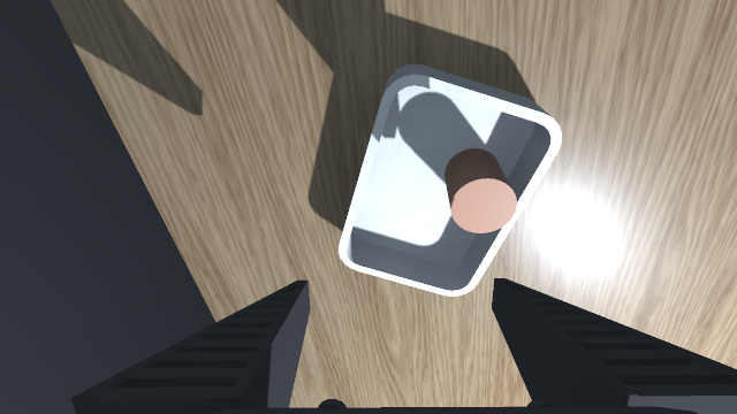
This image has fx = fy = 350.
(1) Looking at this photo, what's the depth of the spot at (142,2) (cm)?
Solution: 14.7
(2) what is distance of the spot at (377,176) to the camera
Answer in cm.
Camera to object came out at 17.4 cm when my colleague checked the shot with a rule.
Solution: 17.4
